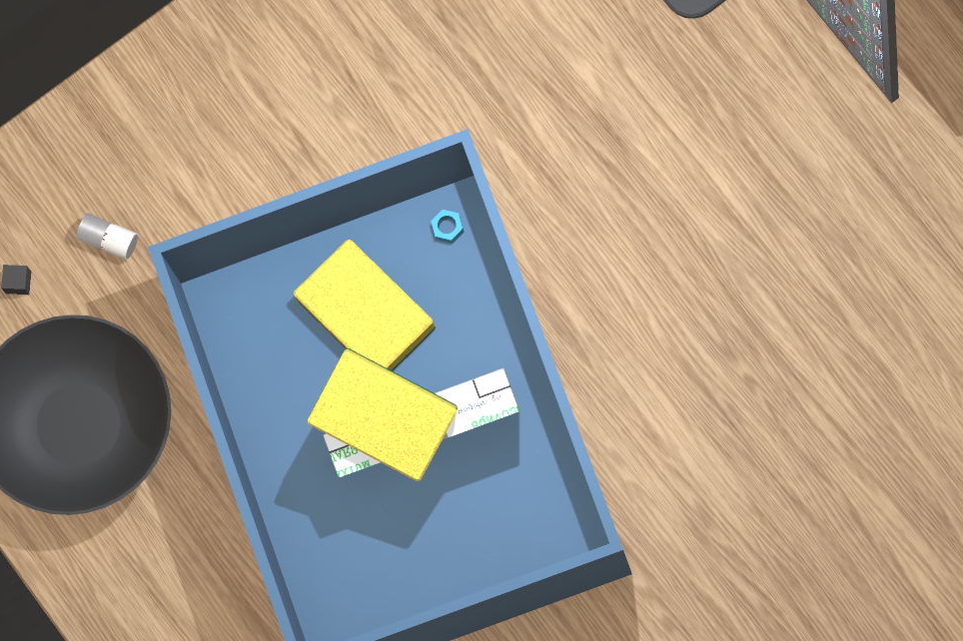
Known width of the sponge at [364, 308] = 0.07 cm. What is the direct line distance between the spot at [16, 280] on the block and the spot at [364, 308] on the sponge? Around 0.32 m.
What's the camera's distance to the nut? 4.43 m from the camera.
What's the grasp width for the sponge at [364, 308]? About 0.07 m, going by the photo. Is 0.07 cm a typo?
